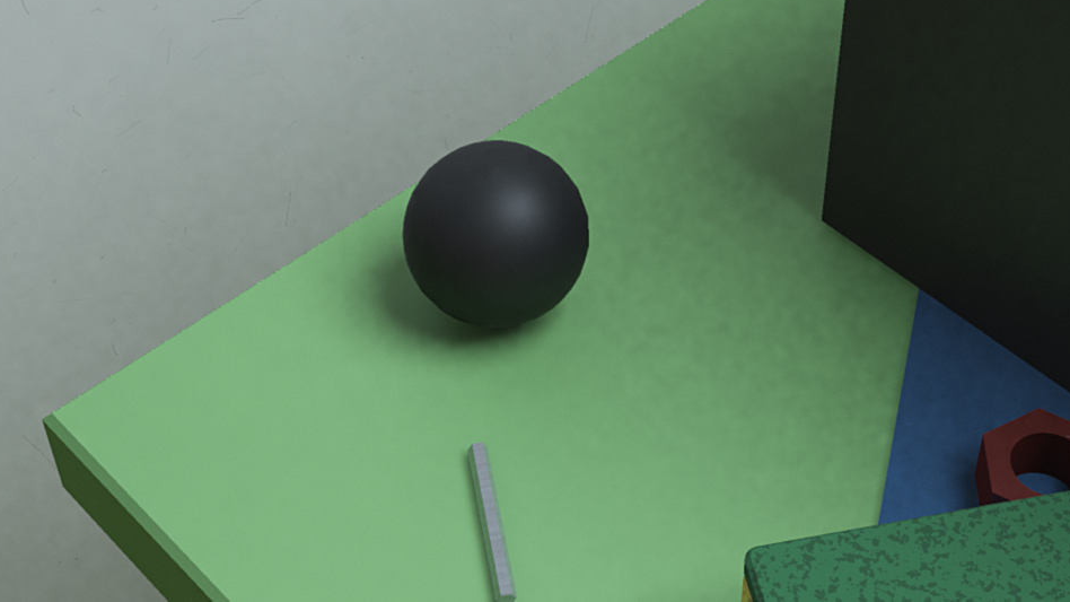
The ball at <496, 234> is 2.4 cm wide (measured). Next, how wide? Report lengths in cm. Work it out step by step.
Real size = 2.4 cm (your figure)
So the width is 2.4 cm.
